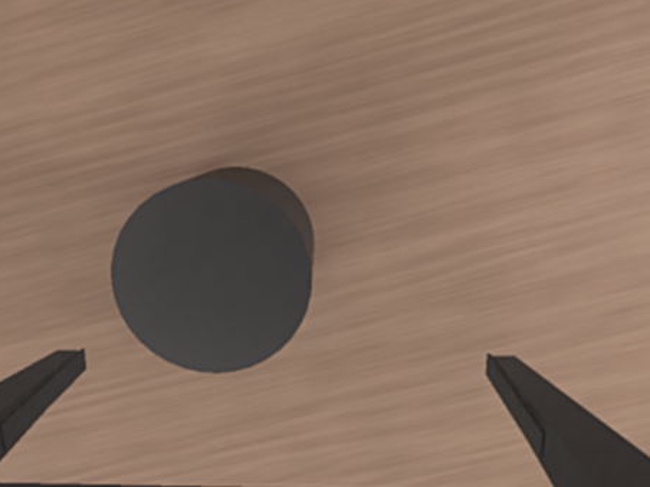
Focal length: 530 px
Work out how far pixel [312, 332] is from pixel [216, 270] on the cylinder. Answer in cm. 6.2 centimeters.
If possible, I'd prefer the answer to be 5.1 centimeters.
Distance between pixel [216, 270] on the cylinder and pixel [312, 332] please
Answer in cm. 6.2 centimeters.
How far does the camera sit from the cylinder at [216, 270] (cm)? 13.7 centimeters.
